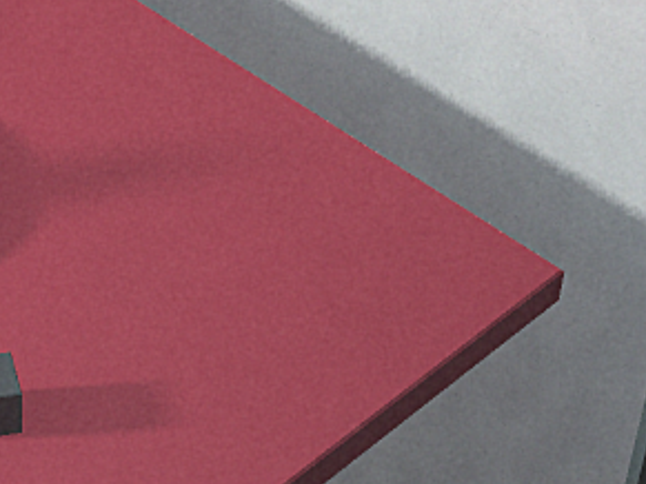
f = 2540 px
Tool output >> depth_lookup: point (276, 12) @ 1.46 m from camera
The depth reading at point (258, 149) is 1.29 m.
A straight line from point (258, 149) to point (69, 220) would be 0.11 m long.
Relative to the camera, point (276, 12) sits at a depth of 1.46 m.
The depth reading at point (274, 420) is 1.16 m.
